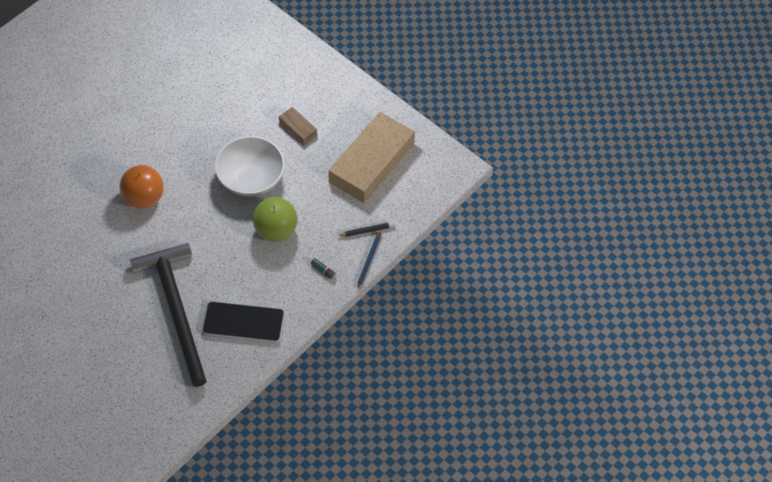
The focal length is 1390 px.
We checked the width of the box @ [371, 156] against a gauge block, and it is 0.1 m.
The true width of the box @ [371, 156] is 0.1 m.
